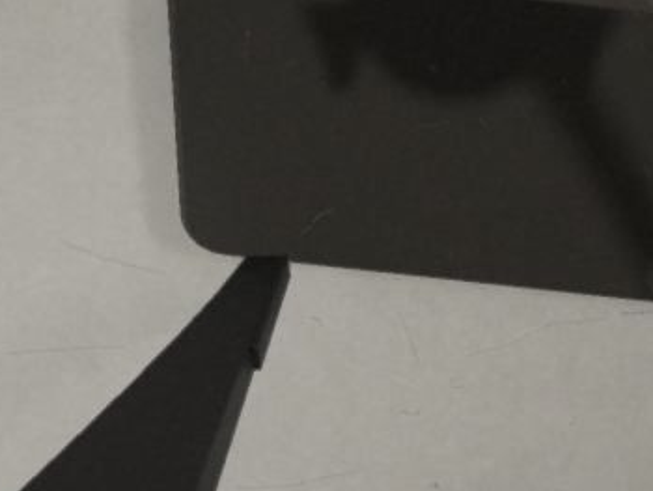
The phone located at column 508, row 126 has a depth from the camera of 14.7 cm.
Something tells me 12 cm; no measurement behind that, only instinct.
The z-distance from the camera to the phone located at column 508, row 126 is 14.7 cm.
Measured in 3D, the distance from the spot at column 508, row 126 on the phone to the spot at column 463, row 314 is 6.1 cm.
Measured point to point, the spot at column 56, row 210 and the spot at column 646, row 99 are 14.7 cm apart.
